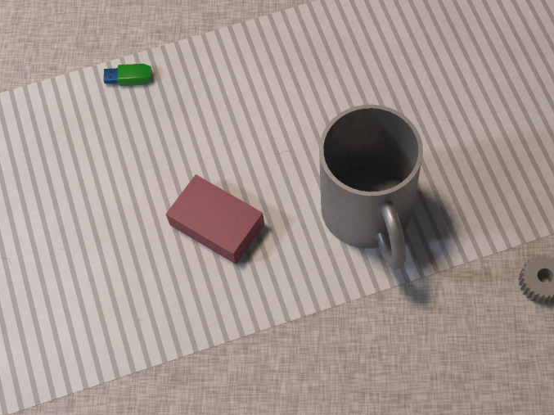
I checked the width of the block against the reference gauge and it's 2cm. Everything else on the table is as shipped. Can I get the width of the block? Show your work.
Actual size = 2.0 cm (given)
So the width is 2.0 cm.
